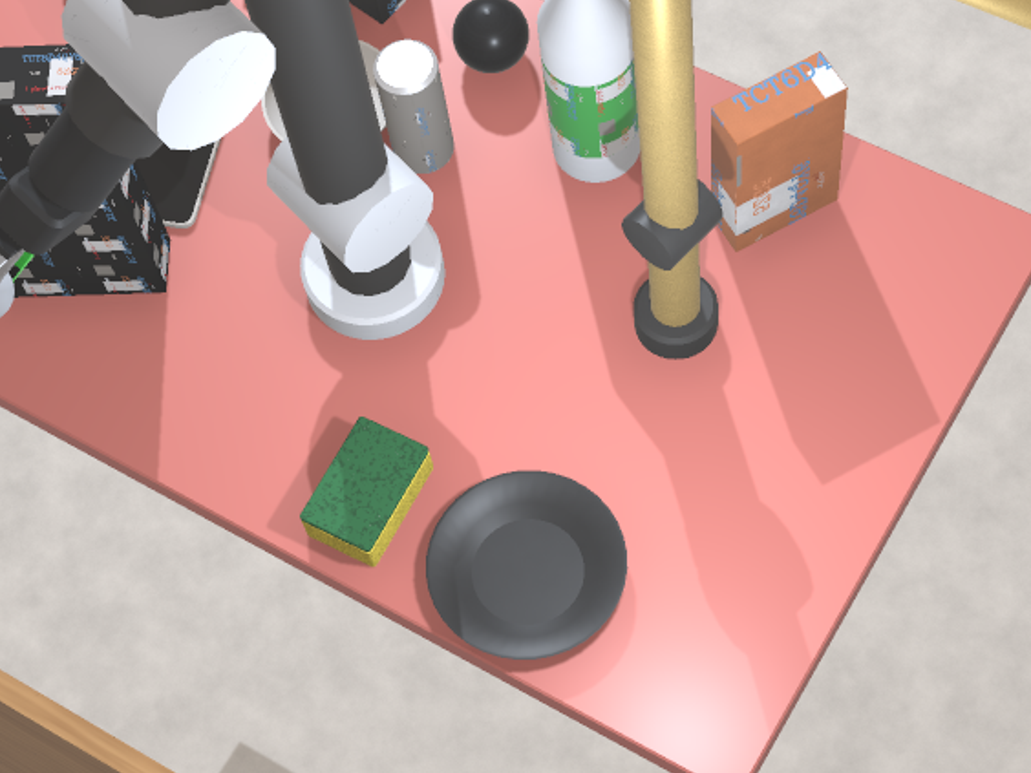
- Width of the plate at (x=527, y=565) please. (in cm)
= 16
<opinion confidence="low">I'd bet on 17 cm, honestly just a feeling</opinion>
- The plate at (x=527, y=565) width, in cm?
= 16
